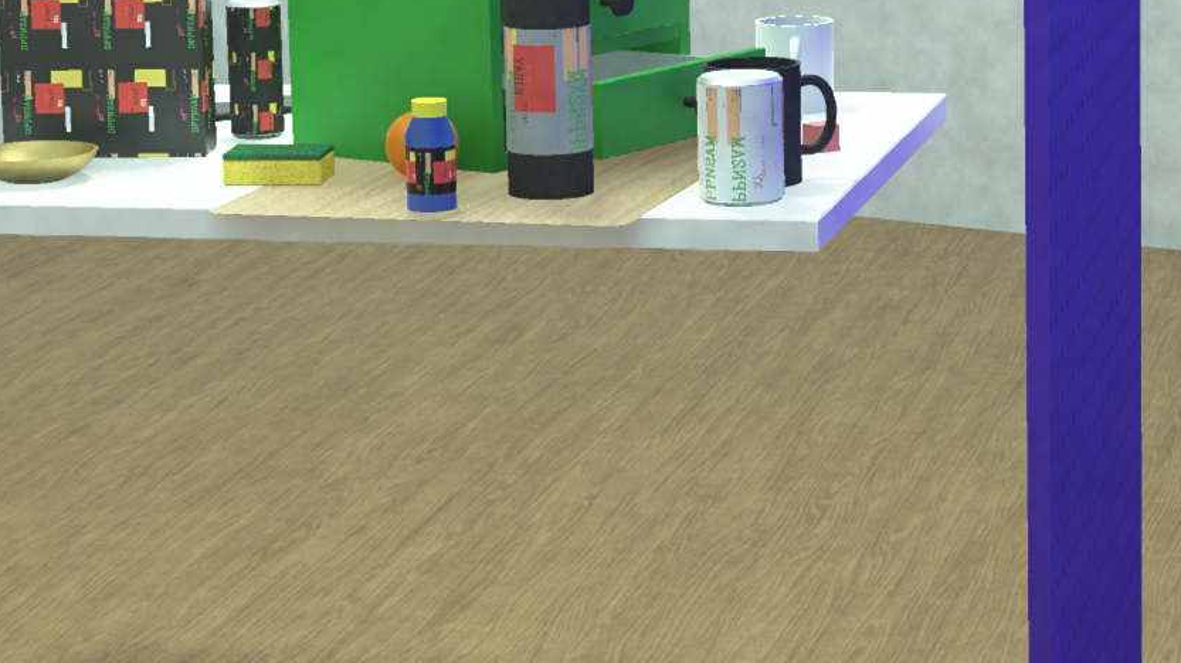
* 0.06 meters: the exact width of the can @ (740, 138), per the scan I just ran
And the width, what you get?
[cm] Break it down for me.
True span = 6.0 cm (as stated)
There's nothing to calculate: the width is 6.0 cm.
